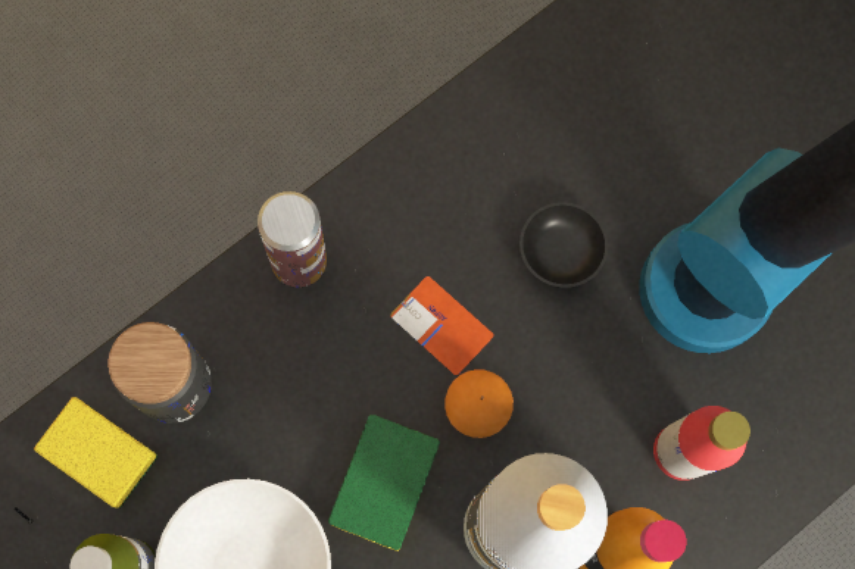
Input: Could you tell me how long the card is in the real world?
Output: 3.3 inches.
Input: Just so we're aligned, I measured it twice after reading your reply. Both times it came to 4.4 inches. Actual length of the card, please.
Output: 4.4 inches.
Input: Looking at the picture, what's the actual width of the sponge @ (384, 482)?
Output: 3.5 inches.
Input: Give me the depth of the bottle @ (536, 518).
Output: 42.3 inches.
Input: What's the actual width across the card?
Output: 2.8 inches.
